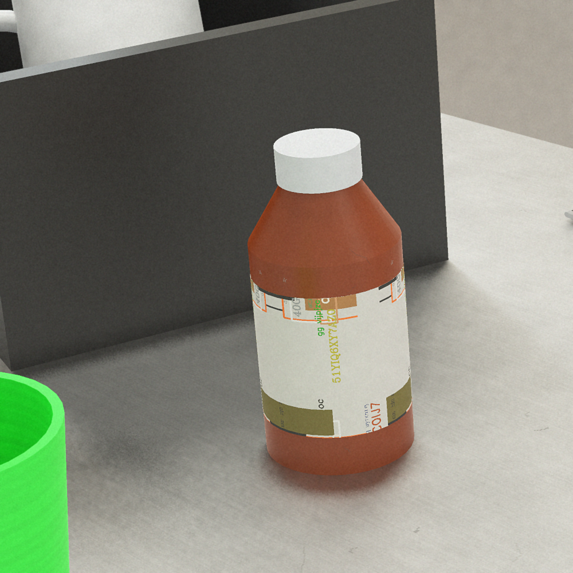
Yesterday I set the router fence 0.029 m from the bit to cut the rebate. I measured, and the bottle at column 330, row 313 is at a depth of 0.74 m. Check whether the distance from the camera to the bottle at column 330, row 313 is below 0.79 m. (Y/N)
Y
